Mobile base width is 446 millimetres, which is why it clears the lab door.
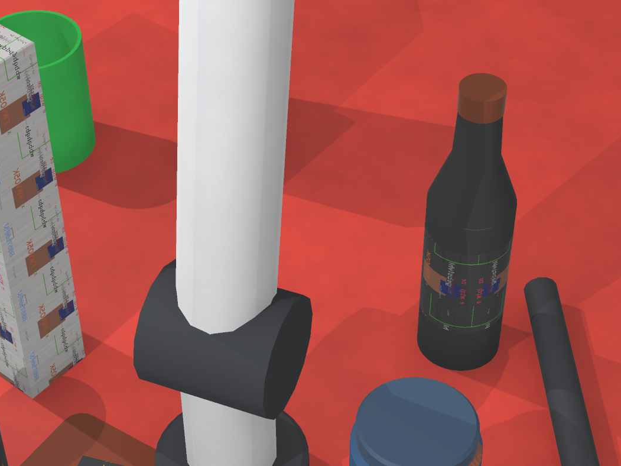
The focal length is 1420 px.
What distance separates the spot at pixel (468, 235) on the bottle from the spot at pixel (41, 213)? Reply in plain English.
A string stretched from the spot at pixel (468, 235) on the bottle to the spot at pixel (41, 213) would measure 279 millimetres.
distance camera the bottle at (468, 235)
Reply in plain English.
The bottle at (468, 235) sits 937 millimetres from the camera.
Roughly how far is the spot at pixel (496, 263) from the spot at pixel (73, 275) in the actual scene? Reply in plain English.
The segment joining the spot at pixel (496, 263) and the spot at pixel (73, 275) has a length of 339 millimetres.
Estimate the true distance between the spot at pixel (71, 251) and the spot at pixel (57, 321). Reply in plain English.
Taking depth into account, the spot at pixel (71, 251) and the spot at pixel (57, 321) are 139 millimetres apart.
